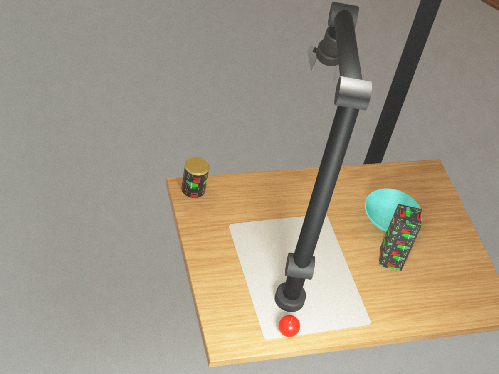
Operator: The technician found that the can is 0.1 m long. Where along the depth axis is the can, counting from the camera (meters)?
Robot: 2.14 m
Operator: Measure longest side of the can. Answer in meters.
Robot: 0.1 m
